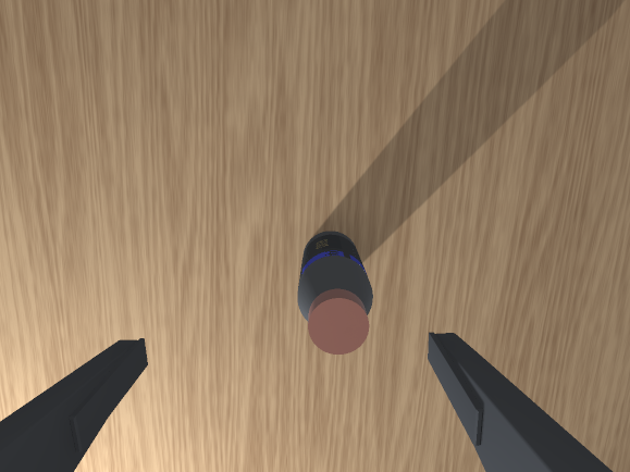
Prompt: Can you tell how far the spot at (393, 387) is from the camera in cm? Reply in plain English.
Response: It's roughly 34.1 centimeters from the lens.

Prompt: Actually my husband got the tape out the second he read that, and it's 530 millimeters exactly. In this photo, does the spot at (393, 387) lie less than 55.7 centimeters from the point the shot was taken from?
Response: Yep.

